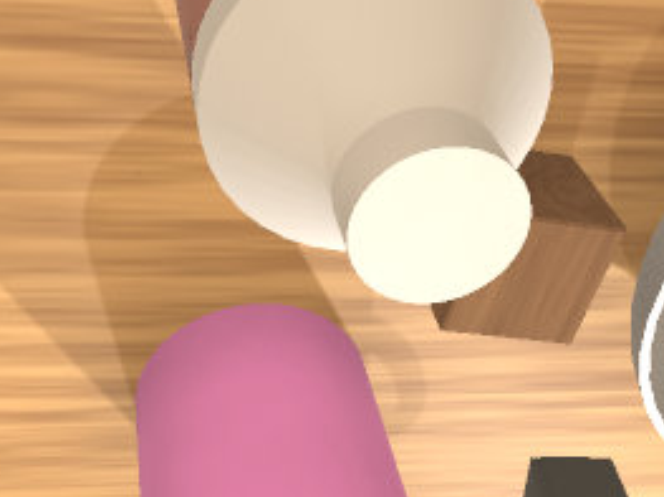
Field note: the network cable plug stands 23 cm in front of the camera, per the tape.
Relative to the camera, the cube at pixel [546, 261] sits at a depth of 31 cm.
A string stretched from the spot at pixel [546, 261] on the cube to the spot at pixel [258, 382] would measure 9 cm.
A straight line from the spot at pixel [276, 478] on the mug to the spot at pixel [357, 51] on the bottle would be 15 cm long.
